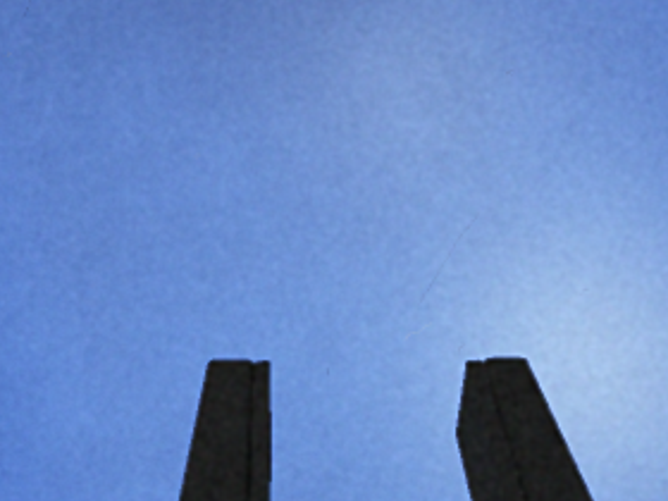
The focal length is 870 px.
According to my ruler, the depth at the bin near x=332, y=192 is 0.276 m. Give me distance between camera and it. It's 0.276 m away.
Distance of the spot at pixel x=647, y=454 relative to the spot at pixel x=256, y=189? Straight line: 0.15 m.
